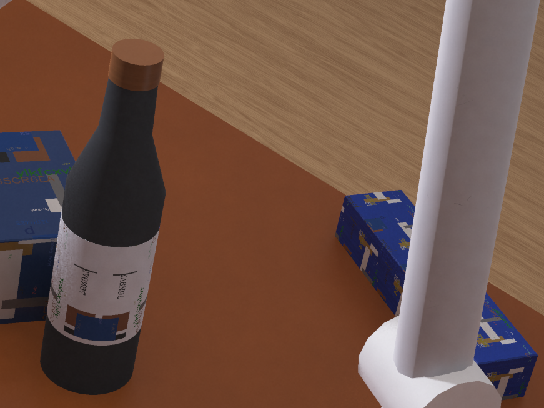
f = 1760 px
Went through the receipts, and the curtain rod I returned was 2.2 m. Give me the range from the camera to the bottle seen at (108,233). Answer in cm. 103.5 cm
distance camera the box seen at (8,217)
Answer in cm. 112.5 cm
